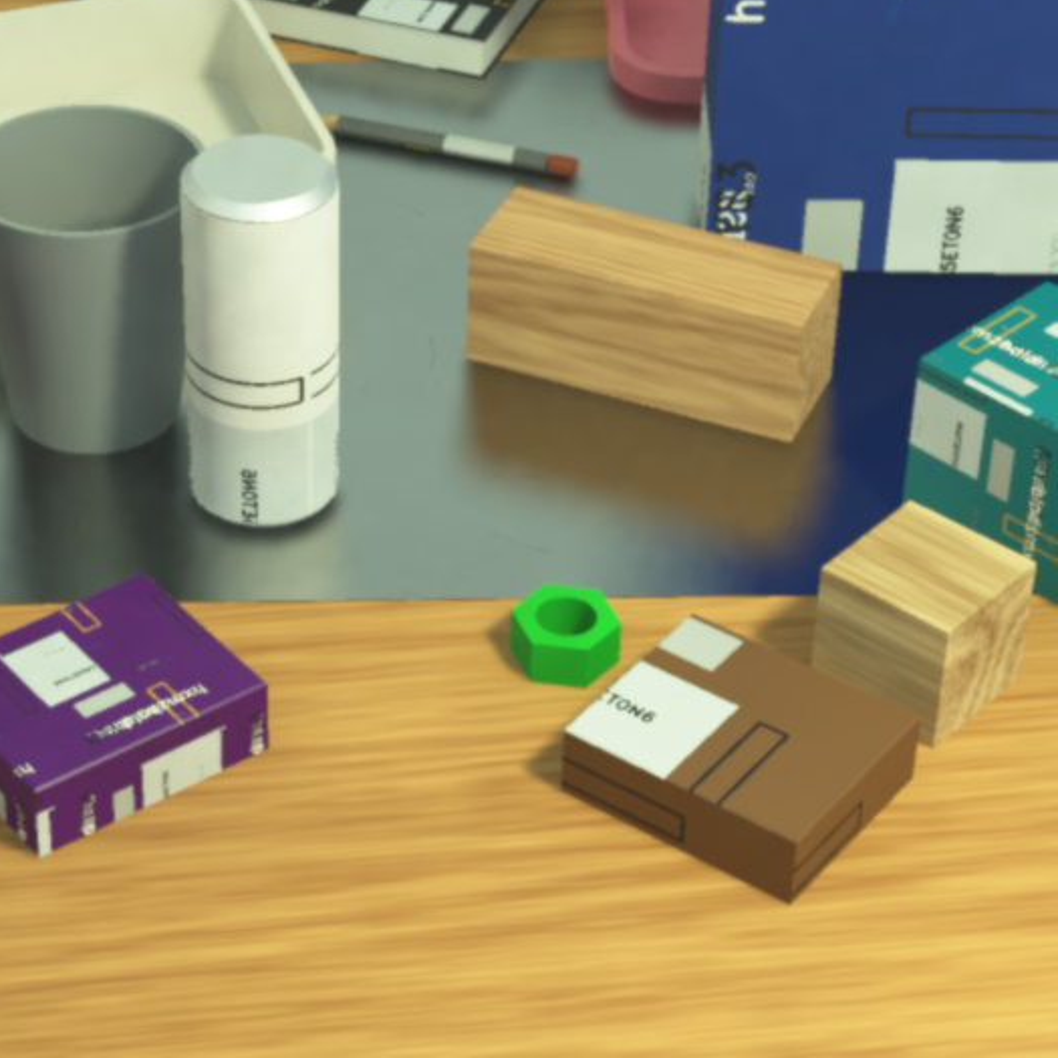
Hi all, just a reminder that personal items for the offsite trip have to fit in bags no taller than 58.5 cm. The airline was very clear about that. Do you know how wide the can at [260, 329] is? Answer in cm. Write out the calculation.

Depth ≈ 116.0 cm
Edge pixels: (186, 331), (337, 331)
Size in pixels = 337 - 186 = 151 px
Focal length ≈ 3400 px
True size = depth × size in pixels / focal length = 116.0 × 151 / 3400 = 5.2 cm
